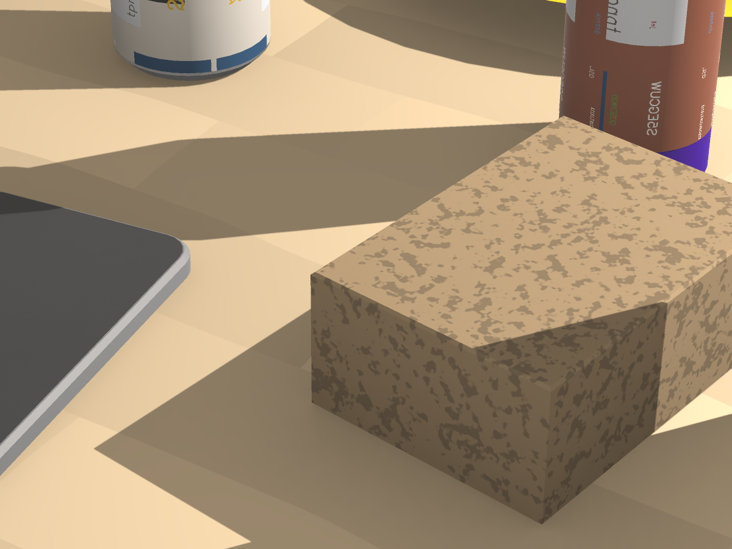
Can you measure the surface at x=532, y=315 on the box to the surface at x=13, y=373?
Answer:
138 millimeters.
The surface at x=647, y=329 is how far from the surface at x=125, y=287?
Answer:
151 millimeters.
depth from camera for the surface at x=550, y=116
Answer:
691 millimeters.
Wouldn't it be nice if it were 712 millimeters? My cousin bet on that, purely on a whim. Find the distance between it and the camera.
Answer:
691 millimeters.
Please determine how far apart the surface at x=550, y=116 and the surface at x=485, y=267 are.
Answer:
160 millimeters.
